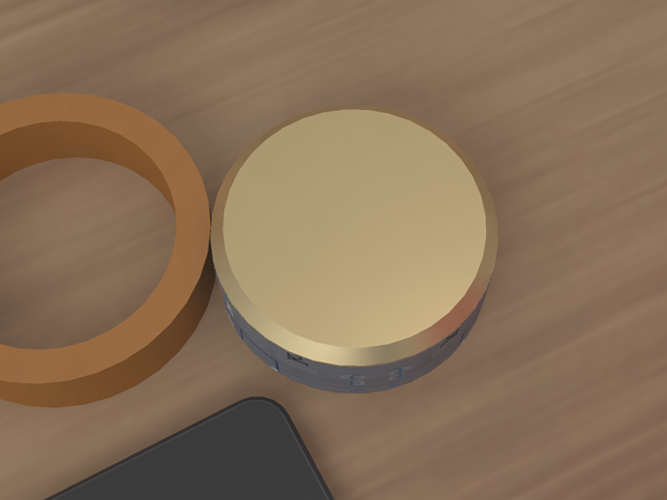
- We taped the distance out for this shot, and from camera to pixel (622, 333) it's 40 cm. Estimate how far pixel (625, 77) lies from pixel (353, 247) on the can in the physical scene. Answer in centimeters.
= 13.8
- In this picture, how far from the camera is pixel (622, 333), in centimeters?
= 40
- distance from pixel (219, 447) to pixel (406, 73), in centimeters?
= 15.7
